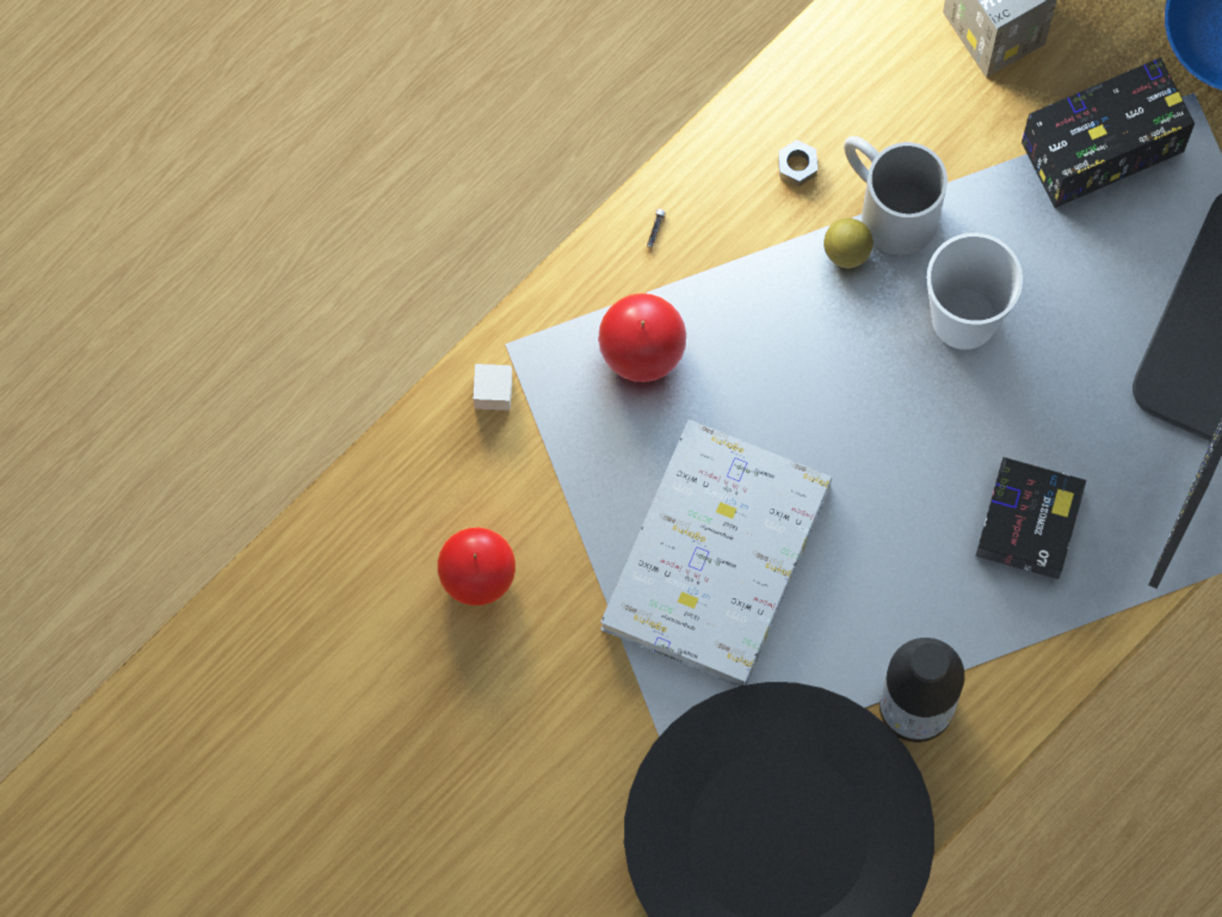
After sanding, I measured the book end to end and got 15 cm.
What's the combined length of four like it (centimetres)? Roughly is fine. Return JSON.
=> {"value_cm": 60}
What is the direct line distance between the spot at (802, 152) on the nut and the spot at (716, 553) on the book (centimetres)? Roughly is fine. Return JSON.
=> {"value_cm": 28}
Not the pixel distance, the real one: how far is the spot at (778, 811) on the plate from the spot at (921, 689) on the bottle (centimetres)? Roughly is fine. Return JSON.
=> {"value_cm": 15}
